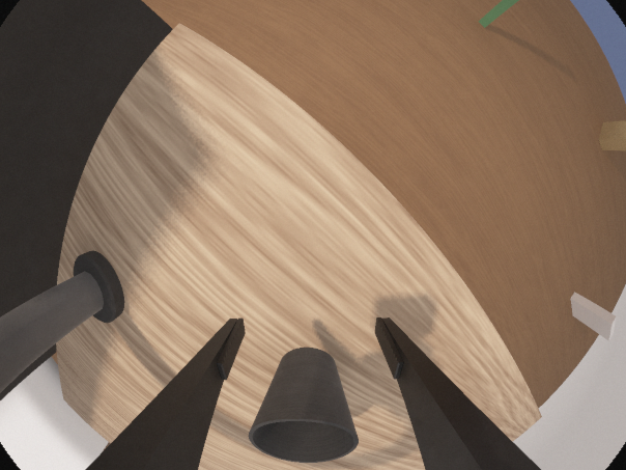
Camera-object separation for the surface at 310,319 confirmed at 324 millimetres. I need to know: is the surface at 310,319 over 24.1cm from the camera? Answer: Yes.
